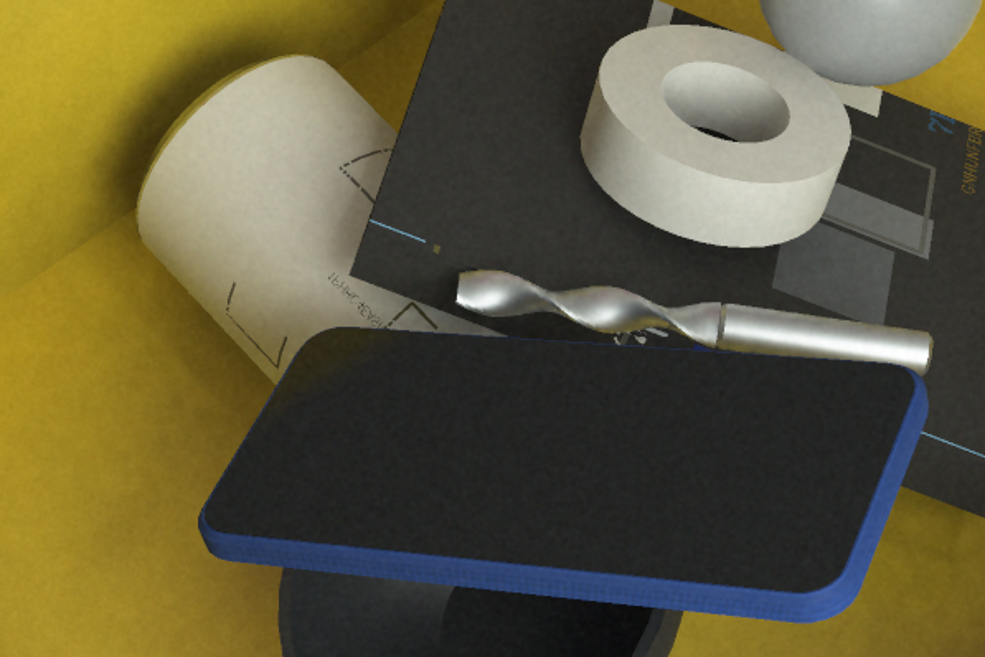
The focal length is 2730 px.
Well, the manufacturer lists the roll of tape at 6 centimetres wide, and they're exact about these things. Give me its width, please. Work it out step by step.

True size: about 6.0 cm (as stated)
So the width is 6.0 cm.
